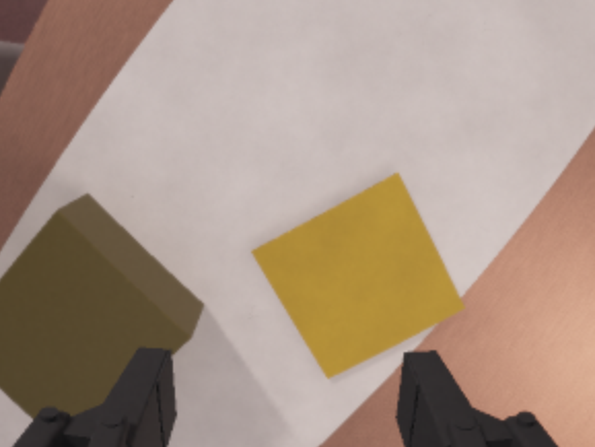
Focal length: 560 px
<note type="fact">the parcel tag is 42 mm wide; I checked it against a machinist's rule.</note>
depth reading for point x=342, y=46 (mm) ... 335
